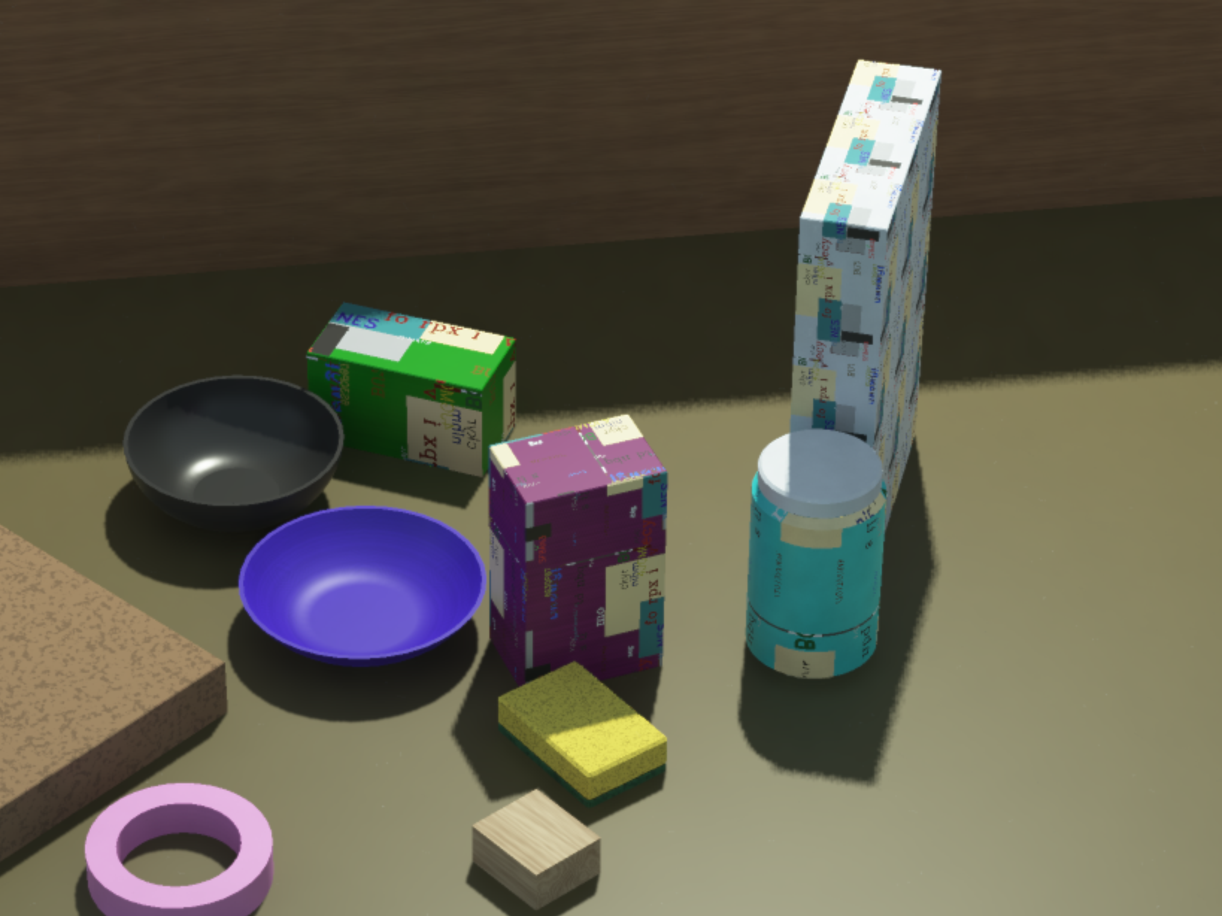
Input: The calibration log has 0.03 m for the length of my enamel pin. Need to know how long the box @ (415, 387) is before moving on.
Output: 0.14 m
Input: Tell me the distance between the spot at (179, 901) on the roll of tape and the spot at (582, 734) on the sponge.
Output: 0.28 m
